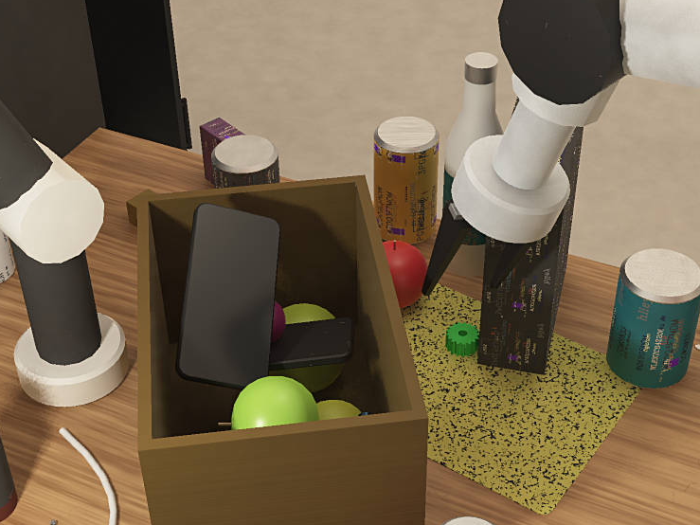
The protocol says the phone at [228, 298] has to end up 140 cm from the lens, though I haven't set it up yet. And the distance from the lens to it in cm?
I'd estimate 97.8 cm.
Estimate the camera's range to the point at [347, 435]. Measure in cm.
Maybe 84 cm.
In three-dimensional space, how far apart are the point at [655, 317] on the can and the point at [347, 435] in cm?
About 34 cm apart.
